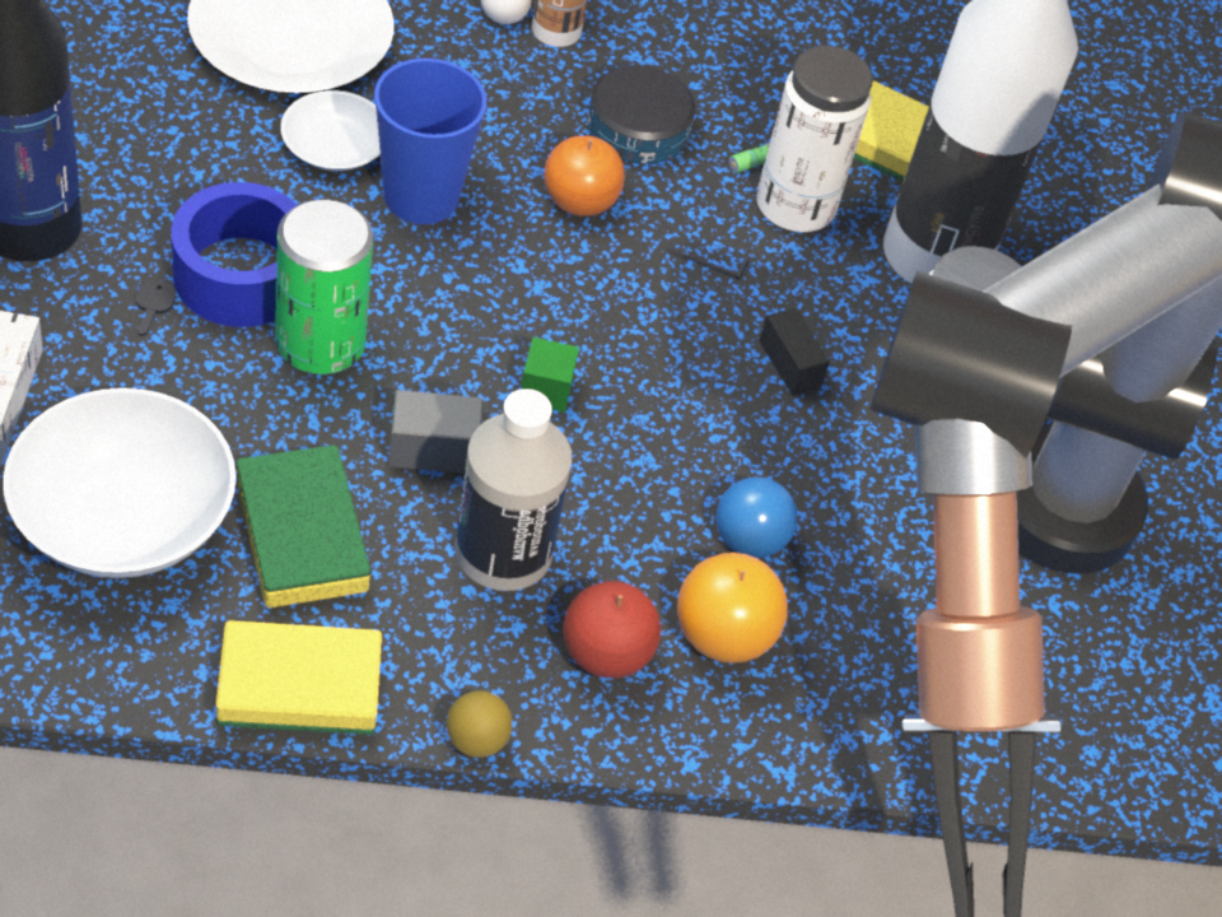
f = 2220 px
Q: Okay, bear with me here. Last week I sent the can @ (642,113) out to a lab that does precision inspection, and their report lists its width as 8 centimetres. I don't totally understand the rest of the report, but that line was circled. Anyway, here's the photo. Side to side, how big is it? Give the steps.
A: Actual span ~ 8.0 cm (as stated)
So the width is 8.0 cm.
